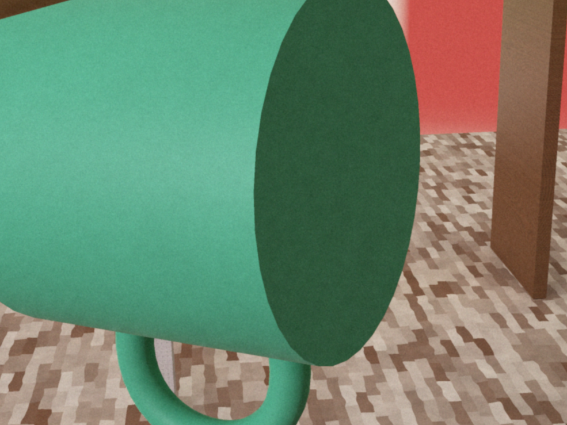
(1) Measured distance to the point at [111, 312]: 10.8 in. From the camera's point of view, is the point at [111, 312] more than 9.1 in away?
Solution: yes
